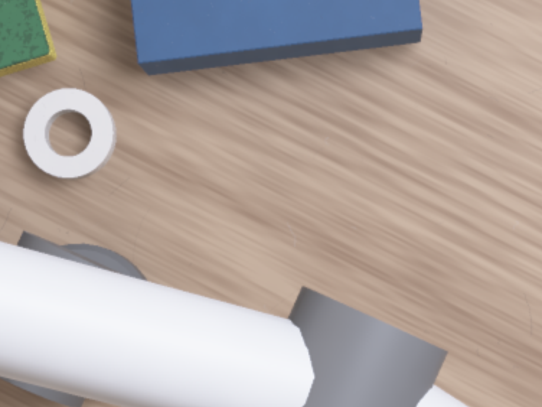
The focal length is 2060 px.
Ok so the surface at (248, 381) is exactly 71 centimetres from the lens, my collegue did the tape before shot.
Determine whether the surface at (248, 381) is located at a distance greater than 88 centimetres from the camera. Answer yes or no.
No.
